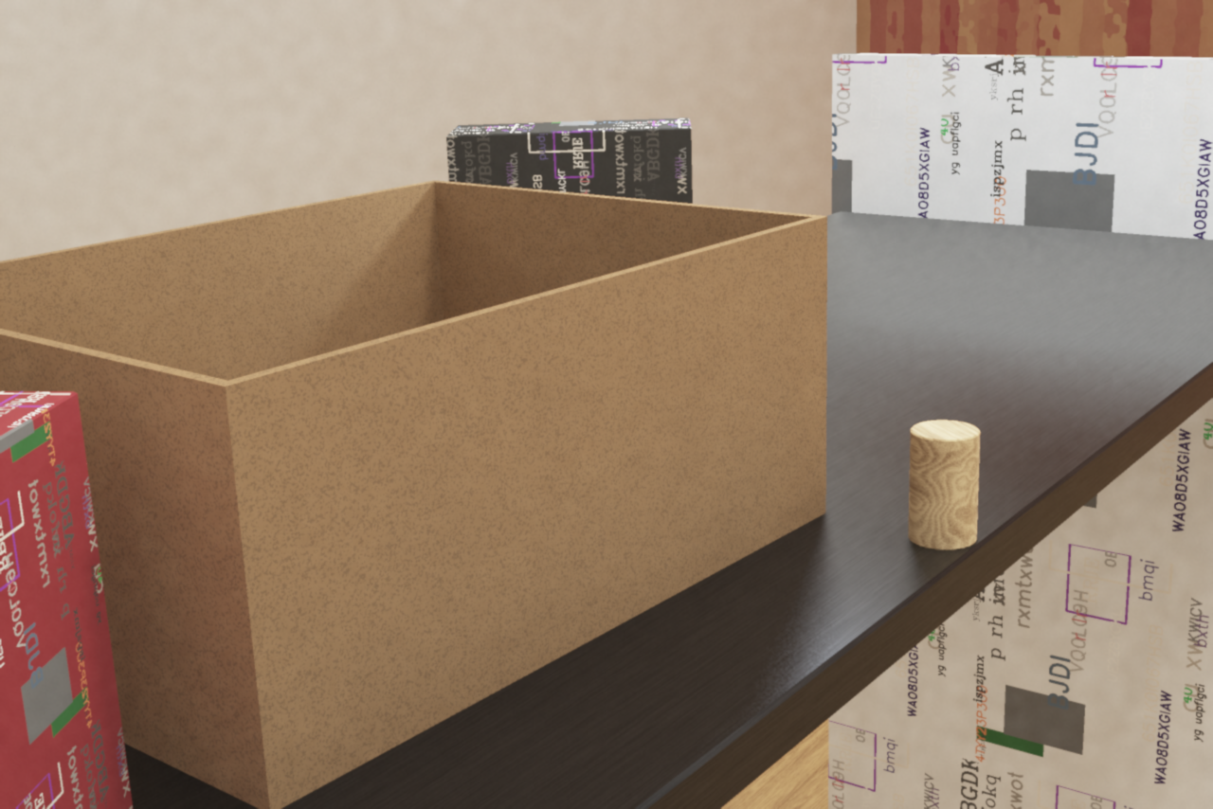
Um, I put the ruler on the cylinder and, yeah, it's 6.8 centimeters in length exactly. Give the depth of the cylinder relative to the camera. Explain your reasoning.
Real size ~ 6.8 cm (as stated)
Edges: (942, 549), (945, 421)
Apparent size = sqrt((945 - 942)**2 + (549 - 421)**2) = 128 px
Focal length ~ 1580 px
Distance from the camera = focal length * real size / apparent size = 1580 * 6.8 / 128 = 83.9 cm
